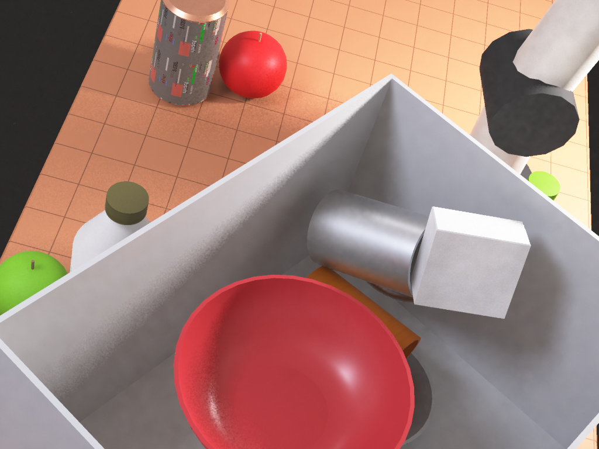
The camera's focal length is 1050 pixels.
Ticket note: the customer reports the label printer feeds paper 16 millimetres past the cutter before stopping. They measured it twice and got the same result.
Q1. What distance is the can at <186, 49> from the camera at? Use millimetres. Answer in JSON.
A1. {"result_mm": 1035}

